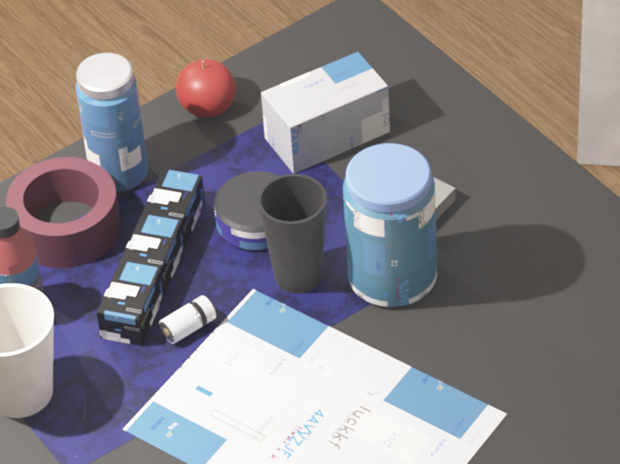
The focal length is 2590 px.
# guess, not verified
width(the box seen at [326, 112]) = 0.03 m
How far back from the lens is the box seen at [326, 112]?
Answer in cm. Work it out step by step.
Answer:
True size: about 9.0 cm
Endpoints: (309, 72), (343, 151)
Size in the image = sqrt((343 - 309)^2 + (151 - 72)^2) = 86 px
Distance from the camera = focal length * true size / size in the image = 2590 * 9.0 / 86 = 271.0 cm
